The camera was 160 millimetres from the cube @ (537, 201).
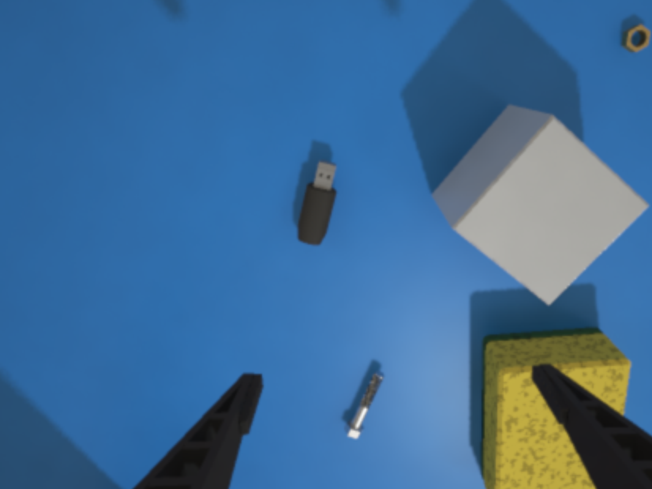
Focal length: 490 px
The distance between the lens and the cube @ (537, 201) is 160 millimetres.
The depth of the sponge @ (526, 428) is 213 millimetres.
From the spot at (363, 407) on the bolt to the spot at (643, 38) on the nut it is 202 millimetres.
